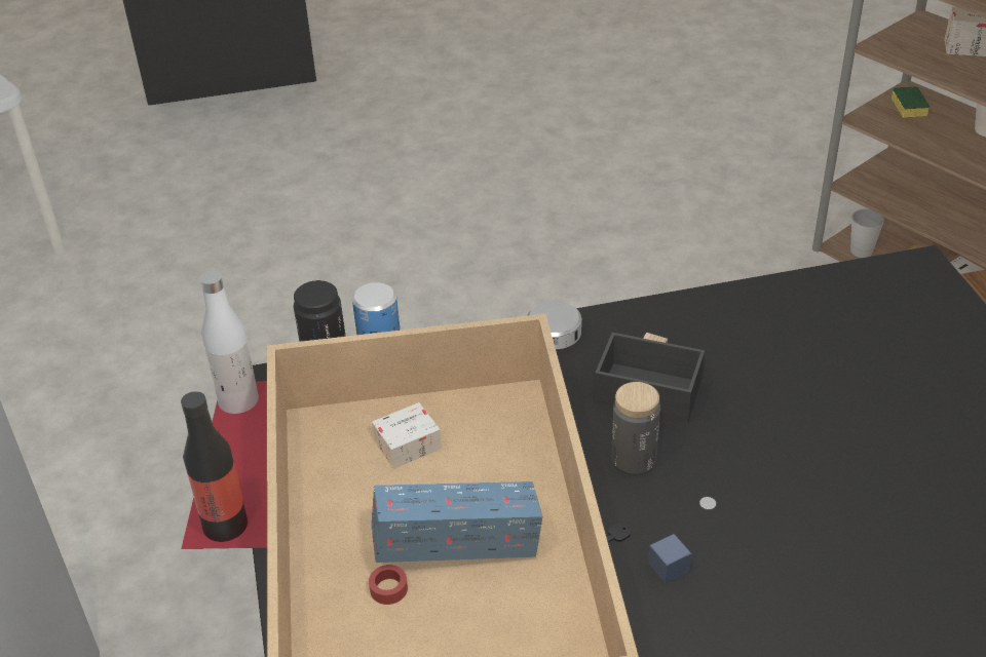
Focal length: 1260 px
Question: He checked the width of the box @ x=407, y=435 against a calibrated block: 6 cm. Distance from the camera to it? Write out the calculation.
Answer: Actual span: about 6.0 cm (your figure)
Edge pixels: (379, 446), (434, 423)
Span in pixels = sqrt((434 - 379)^2 + (446 - 423)^2) = 60 px
Depth = focal length * actual span / span in pixels = 1260 * 6.0 / 60 = 126.0 cm
